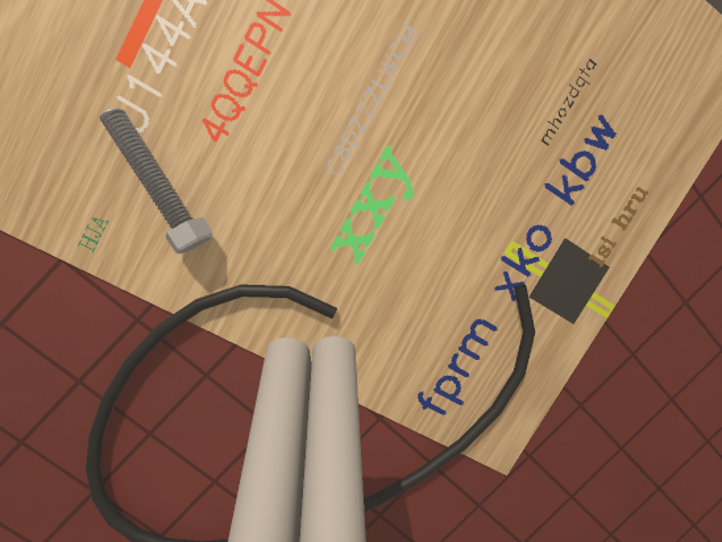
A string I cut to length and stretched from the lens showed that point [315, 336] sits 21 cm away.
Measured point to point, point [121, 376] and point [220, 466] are 8 cm apart.
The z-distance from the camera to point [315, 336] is 21 cm.
